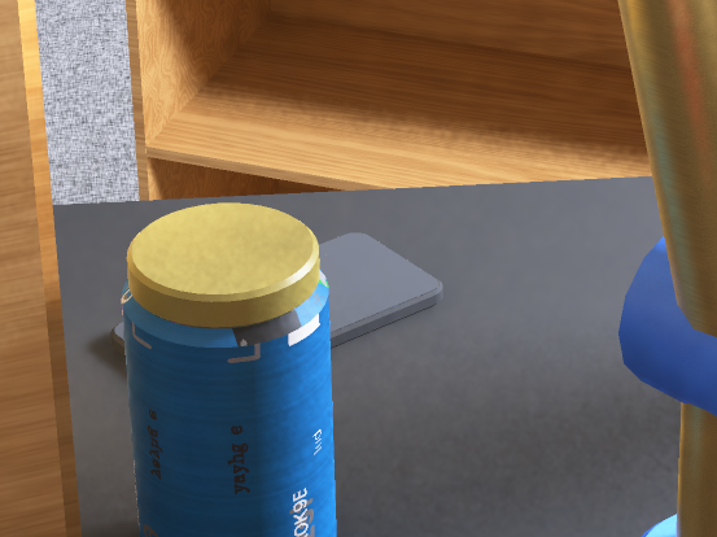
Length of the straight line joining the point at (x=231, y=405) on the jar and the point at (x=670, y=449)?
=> 23.3 centimeters.
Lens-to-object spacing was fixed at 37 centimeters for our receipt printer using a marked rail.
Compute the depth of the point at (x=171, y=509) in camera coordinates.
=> 111.9 centimeters.
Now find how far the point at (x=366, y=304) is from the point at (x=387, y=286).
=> 1.8 centimeters.
